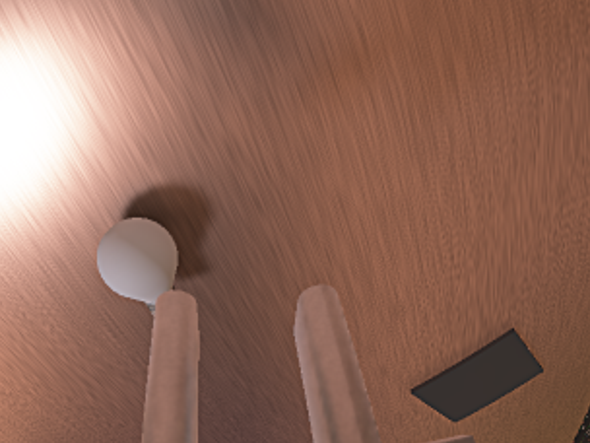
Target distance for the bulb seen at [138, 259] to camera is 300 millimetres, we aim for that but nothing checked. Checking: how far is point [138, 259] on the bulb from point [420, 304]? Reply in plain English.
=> The distance is about 121 millimetres.
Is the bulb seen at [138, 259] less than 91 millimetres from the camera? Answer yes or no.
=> no
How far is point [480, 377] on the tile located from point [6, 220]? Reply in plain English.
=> Looks like 243 millimetres.
